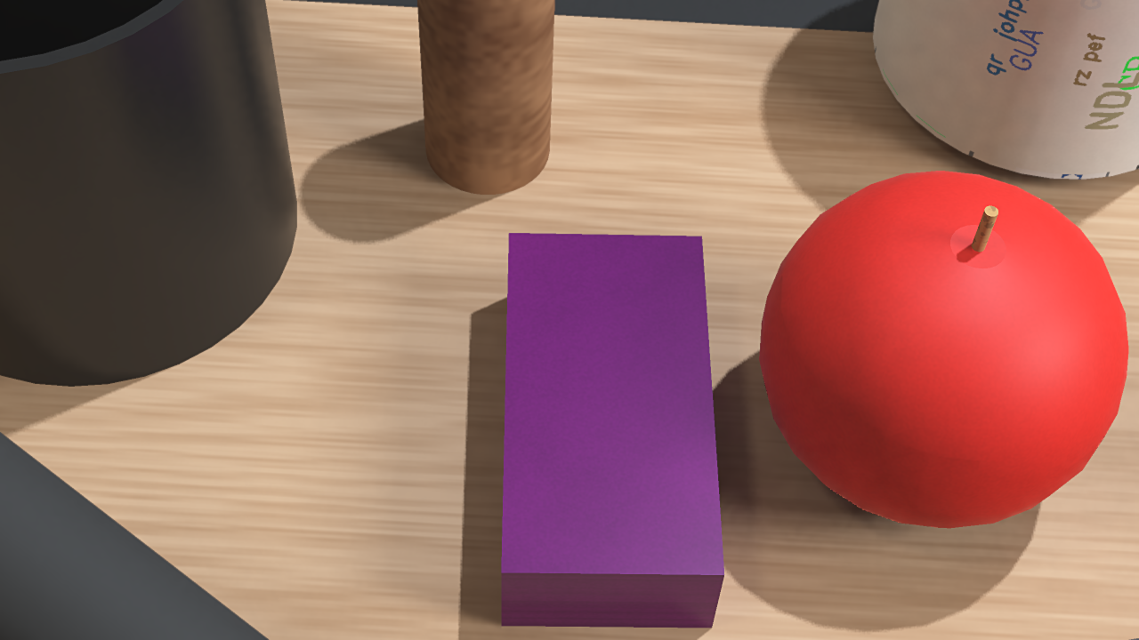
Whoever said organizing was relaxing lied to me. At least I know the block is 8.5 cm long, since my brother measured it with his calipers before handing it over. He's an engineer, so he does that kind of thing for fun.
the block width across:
4.2 cm.
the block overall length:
8.5 cm.
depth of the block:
32.8 cm.
